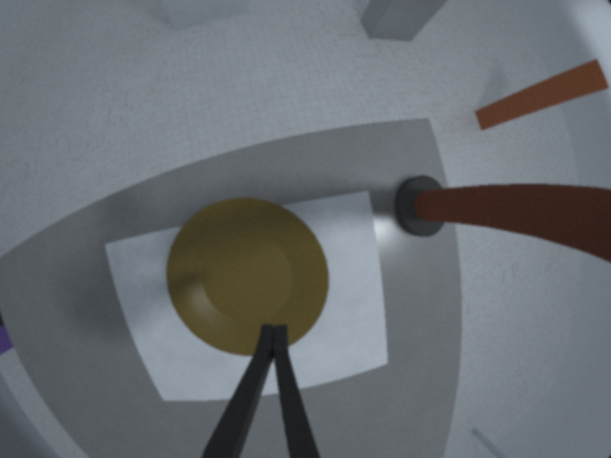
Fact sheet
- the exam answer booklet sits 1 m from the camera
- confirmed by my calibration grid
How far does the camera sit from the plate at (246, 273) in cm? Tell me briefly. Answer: About 29.4 centimetres from the camera.
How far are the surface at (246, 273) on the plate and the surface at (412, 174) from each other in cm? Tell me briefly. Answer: About 27.6 centimetres apart.
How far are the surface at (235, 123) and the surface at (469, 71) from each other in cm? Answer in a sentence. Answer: That's roughly 198.5 centimetres.
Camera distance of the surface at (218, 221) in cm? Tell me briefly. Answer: Around 27.7 centimetres.
